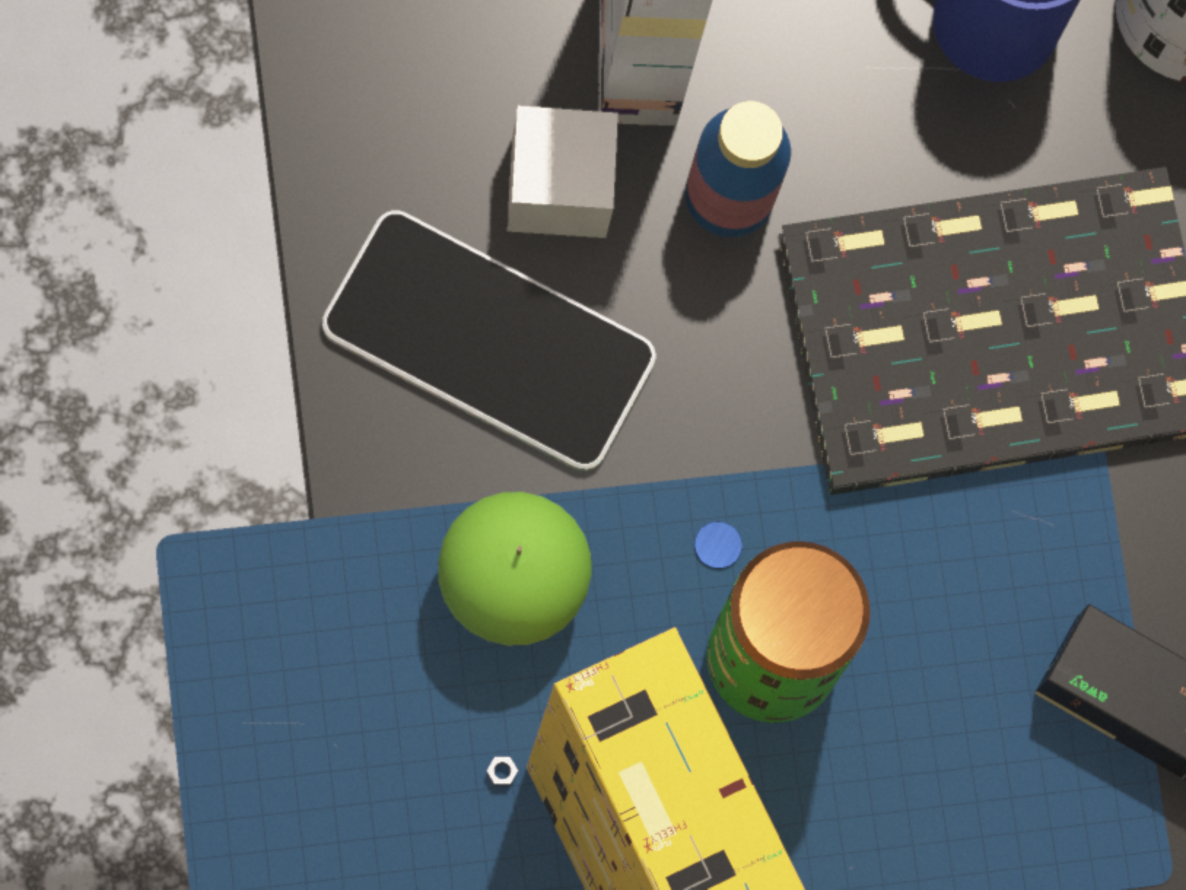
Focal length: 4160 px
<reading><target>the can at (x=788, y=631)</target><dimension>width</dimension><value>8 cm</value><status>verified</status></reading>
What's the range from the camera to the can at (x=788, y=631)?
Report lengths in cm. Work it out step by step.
Actual span = 8.0 cm, as given
Opposite edges: (726, 601), (850, 663)
Apparent span = sqrt((850 - 726)^2 + (663 - 601)^2) = 139 px
Depth = focal length * actual span / apparent span = 4160 * 8.0 / 139 = 239.4 cm
